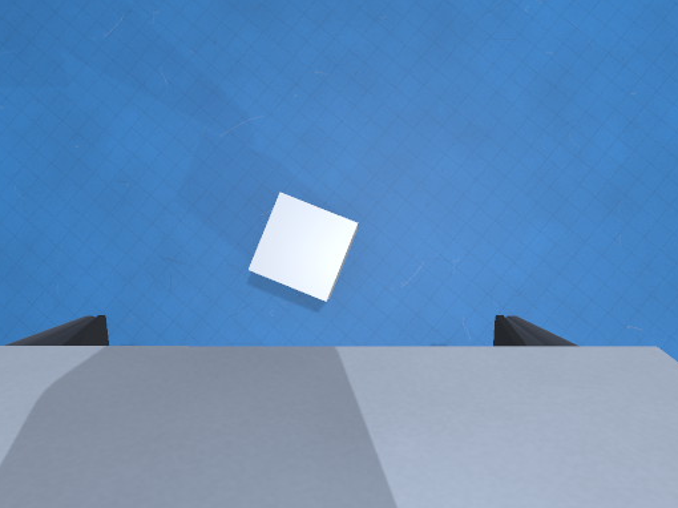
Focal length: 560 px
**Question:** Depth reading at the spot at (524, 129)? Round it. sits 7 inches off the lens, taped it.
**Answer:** The camera sees the spot at (524, 129) at a depth of 7 inches.

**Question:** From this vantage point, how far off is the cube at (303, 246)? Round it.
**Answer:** Along the camera's viewing axis, the cube at (303, 246) is 6 inches out.

